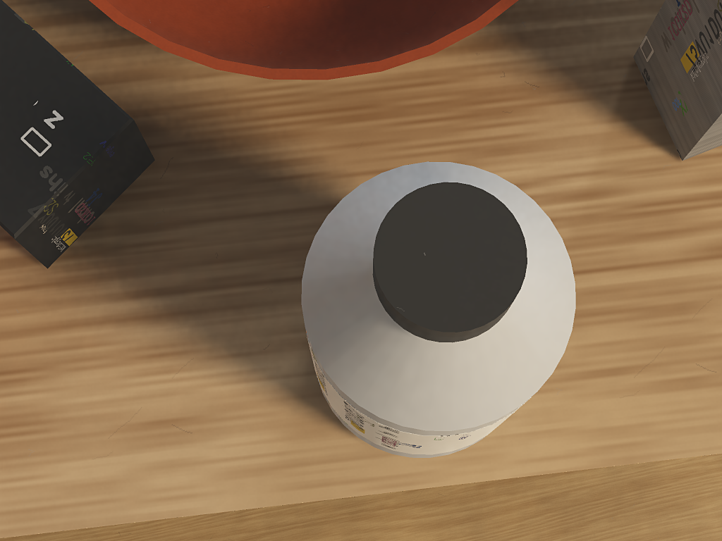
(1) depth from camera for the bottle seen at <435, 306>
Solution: 25.8 centimetres
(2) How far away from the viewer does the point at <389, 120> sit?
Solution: 39.8 centimetres
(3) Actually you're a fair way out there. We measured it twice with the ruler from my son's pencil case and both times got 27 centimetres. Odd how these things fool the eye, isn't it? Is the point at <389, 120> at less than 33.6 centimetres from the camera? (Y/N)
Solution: Y
